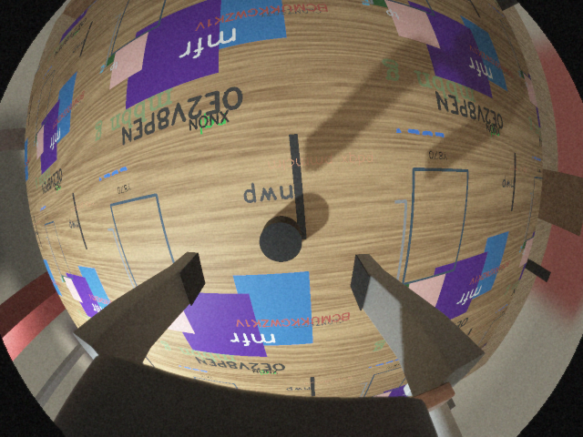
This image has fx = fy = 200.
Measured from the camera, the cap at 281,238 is 15cm away.
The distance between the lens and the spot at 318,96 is 14cm.
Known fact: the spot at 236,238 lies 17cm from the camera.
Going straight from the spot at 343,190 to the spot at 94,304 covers 48cm.
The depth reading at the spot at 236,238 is 17cm.
